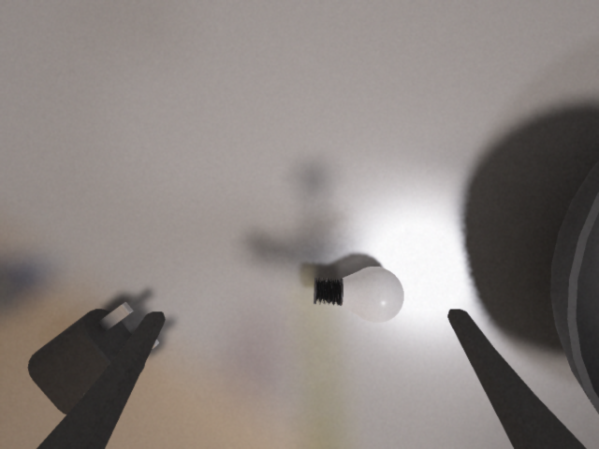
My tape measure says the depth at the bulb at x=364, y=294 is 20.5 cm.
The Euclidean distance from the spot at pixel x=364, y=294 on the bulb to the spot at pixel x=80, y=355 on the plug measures 19.7 cm.
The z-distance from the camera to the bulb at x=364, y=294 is 20.5 cm.
